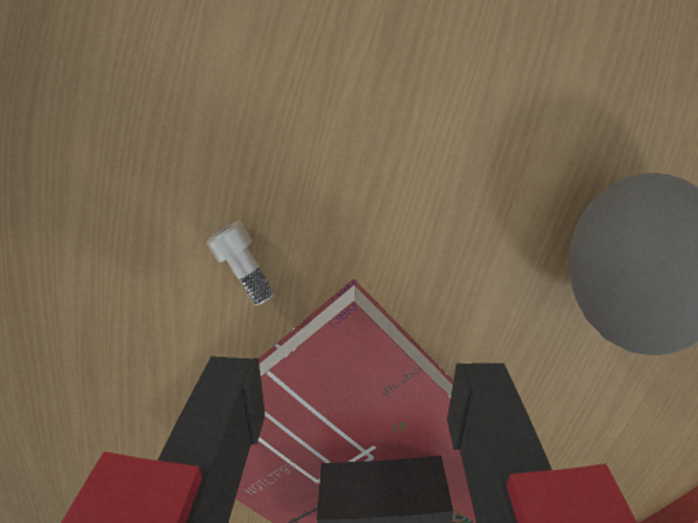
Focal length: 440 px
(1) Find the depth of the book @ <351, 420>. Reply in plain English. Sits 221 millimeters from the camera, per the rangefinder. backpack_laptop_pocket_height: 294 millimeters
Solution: That's 221 millimeters.
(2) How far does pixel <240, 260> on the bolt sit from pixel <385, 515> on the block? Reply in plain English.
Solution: I get 144 millimeters.
